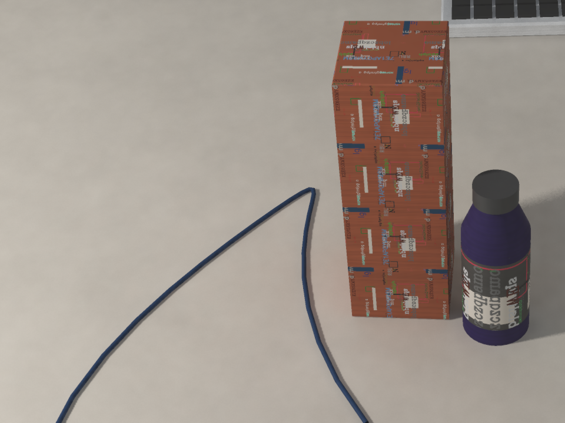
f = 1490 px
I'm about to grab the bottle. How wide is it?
around 1.8 inches

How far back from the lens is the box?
around 37.8 inches

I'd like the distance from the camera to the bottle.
around 38.2 inches

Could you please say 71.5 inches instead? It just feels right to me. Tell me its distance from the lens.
around 38.2 inches

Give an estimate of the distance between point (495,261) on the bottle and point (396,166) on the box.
around 3.6 inches

